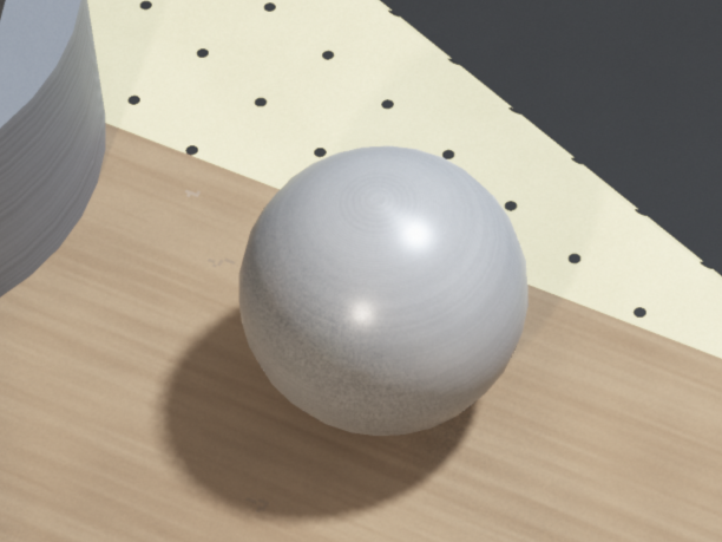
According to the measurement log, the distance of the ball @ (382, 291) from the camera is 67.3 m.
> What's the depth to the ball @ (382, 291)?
It looks closer to 67.3 centimetres, so I'd double-check that 67.3 m.
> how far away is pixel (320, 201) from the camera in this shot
68.2 centimetres
